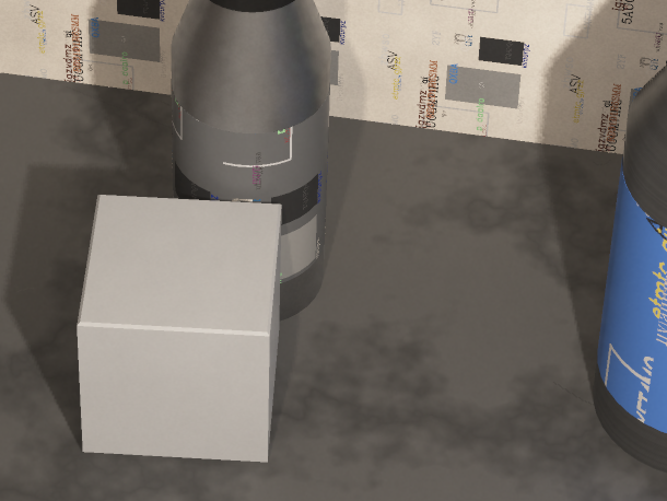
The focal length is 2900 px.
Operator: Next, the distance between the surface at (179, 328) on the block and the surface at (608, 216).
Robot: 16.3 centimeters.
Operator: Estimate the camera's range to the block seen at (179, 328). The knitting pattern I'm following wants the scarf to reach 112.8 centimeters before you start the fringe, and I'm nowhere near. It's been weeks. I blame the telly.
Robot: 74.1 centimeters.
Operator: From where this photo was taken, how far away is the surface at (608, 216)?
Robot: 84.8 centimeters.
